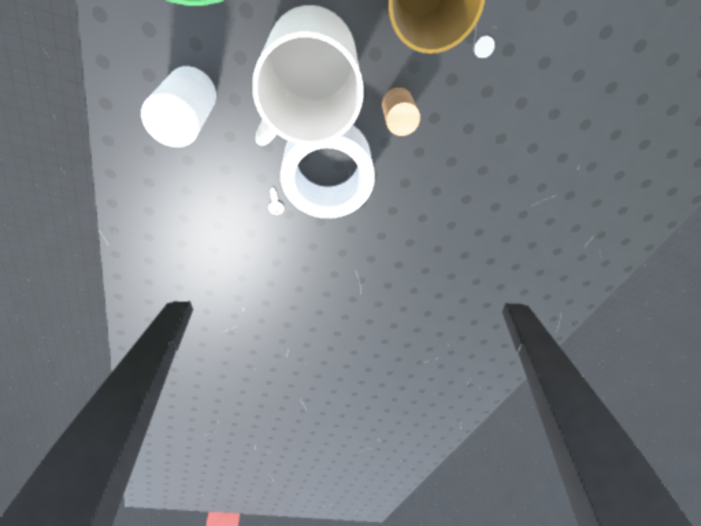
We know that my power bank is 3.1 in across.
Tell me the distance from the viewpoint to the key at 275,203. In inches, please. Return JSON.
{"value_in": 21}
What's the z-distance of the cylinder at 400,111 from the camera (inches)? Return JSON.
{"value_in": 16.5}
